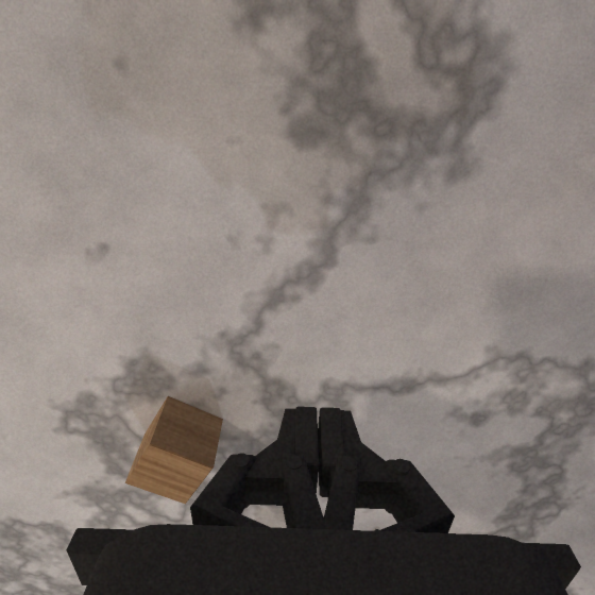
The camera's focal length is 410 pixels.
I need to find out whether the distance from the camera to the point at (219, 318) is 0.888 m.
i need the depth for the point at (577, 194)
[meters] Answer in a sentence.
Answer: Seen from the camera, the point at (577, 194) lies at a depth of 0.163 m.
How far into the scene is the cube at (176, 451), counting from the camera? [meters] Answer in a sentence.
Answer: The camera sees the cube at (176, 451) at a depth of 0.187 m.
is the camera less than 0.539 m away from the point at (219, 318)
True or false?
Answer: true
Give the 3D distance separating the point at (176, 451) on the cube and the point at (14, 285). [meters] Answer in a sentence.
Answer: Between the point at (176, 451) on the cube and the point at (14, 285), the distance is 0.103 m.
